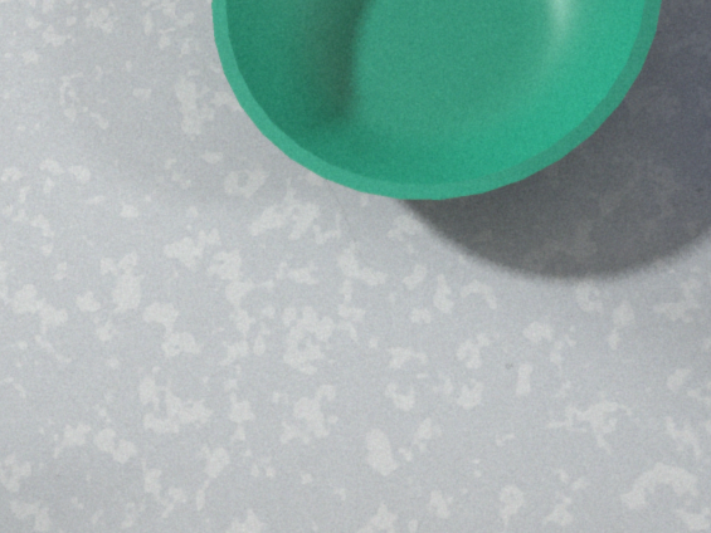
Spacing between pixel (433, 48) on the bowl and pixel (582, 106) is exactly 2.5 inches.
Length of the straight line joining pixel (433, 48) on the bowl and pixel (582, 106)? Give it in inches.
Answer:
2.5
